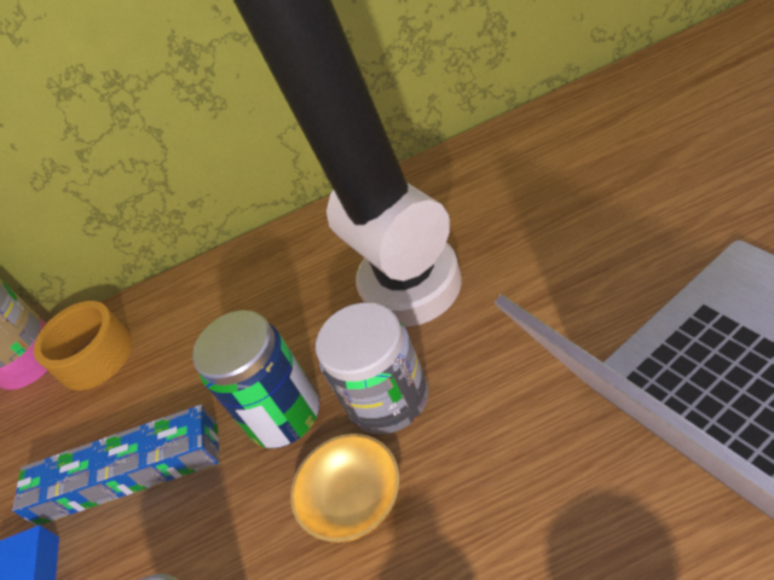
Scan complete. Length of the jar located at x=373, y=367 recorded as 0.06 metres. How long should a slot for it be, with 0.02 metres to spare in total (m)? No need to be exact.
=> 0.08
